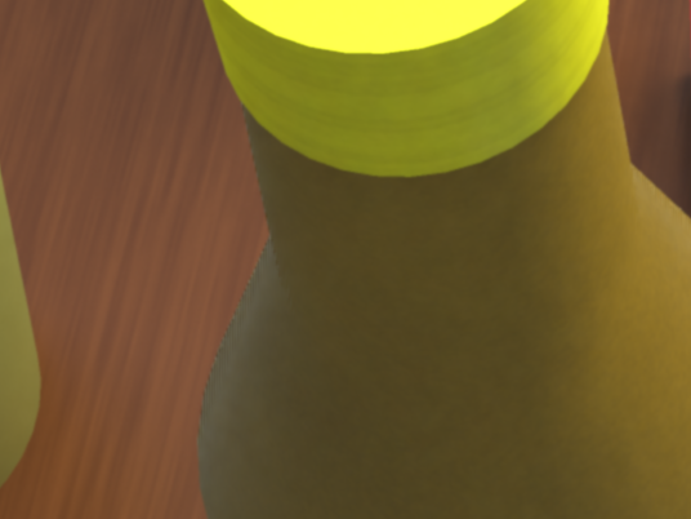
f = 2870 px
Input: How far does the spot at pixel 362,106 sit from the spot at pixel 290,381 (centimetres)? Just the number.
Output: 5.5
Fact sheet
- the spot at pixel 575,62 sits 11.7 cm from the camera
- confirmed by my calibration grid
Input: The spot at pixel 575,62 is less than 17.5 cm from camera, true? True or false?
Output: True
